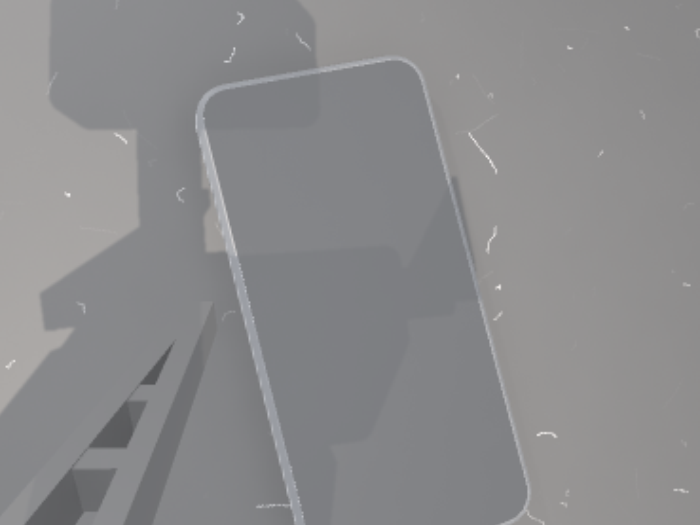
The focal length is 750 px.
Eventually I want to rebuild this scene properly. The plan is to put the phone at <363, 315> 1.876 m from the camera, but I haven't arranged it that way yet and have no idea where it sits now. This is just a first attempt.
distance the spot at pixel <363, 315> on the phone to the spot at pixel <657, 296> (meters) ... 0.111
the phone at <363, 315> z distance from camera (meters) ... 0.228
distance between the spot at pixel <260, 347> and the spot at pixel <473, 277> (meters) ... 0.07
